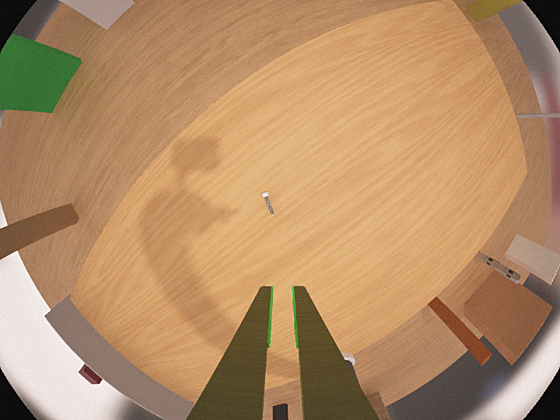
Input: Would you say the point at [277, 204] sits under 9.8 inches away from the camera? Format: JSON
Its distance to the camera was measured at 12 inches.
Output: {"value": false}
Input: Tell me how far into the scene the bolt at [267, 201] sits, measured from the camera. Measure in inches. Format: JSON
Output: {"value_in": 11.7}
